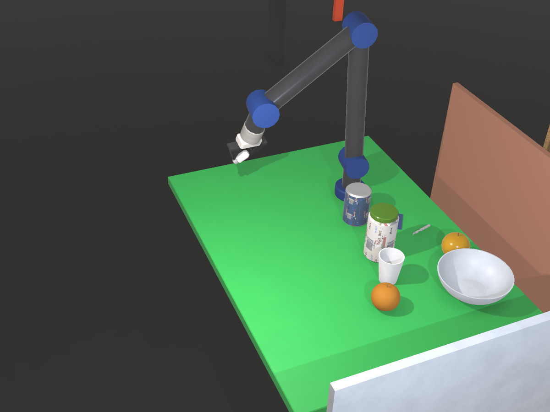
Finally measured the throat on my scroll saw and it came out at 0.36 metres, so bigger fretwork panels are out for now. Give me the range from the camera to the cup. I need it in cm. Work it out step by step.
Physical size ~ 5.8 cm
Opposite edges: (378, 266), (401, 266)
Size in the image = 401 - 378 = 23 px
Focal length ~ 730 px
Distance from the camera = focal length * physical size / size in the image = 730 * 5.8 / 23 = 184.1 cm
